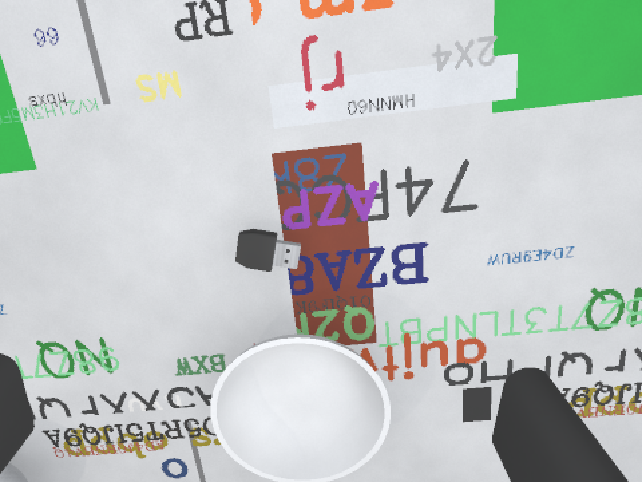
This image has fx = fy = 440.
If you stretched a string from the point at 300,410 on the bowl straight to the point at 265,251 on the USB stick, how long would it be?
Roughly 9.6 cm
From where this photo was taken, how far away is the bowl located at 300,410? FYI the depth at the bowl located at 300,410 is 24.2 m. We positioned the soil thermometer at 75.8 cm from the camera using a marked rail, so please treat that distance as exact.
That 24.2 m doesn't fit this picture. I'd estimate 24.2 cm.
